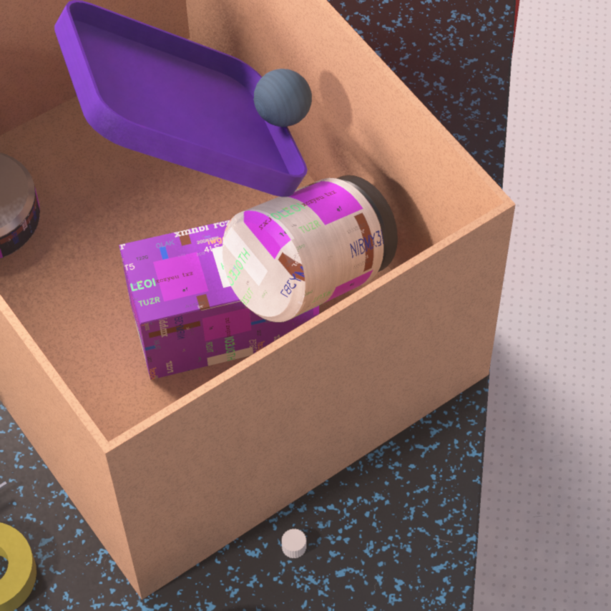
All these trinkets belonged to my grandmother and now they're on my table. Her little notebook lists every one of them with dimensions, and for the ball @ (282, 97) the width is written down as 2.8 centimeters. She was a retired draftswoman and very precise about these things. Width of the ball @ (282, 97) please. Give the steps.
Actual size = 2.8 cm (as stated)
So the width is 2.8 cm.
